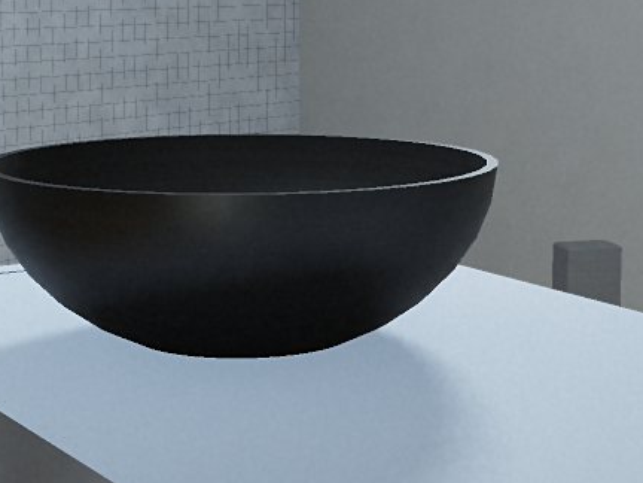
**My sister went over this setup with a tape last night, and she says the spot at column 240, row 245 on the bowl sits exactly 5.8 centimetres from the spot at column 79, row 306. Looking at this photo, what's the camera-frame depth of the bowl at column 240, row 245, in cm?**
40.8 centimeters.

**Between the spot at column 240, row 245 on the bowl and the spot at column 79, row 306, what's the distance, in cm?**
5.8 centimeters.

